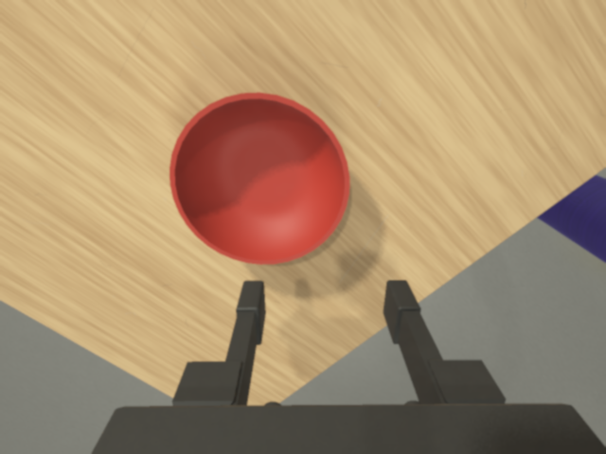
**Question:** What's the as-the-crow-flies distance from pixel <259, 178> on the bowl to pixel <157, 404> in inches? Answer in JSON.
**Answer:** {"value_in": 66.3}

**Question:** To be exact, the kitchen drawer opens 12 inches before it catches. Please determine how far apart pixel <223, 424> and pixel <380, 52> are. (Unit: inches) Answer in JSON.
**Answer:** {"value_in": 7.7}

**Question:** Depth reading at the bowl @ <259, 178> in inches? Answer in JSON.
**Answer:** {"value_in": 8.7}

